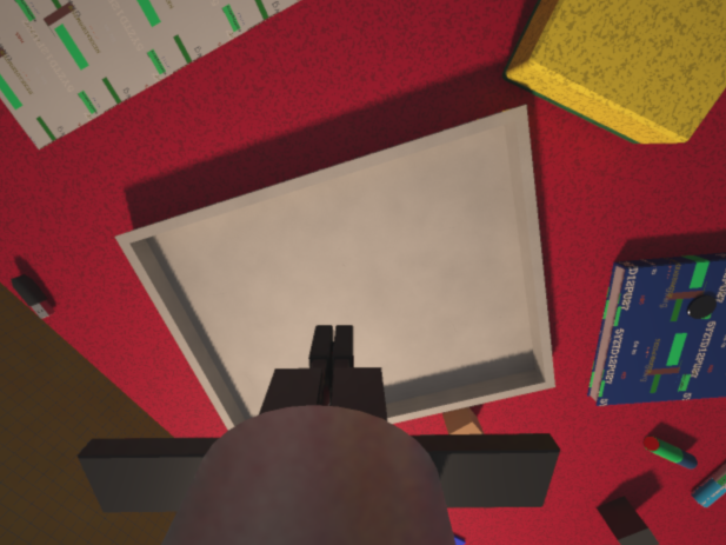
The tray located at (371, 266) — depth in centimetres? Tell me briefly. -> 25.1 cm.
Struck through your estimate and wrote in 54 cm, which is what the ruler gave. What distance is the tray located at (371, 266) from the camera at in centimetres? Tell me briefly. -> The answer is 54 cm.
